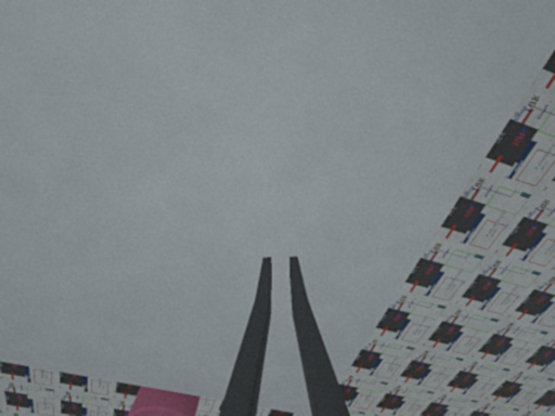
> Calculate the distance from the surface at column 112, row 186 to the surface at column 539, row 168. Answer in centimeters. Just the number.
139.1
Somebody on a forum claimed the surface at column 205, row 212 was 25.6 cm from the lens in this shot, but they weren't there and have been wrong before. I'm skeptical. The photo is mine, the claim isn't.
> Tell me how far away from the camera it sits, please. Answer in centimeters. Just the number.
24.6
